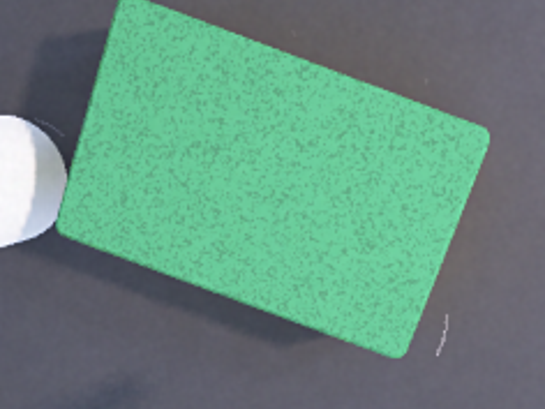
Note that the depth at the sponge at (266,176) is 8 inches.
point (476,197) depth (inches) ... 9
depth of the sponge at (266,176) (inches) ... 8
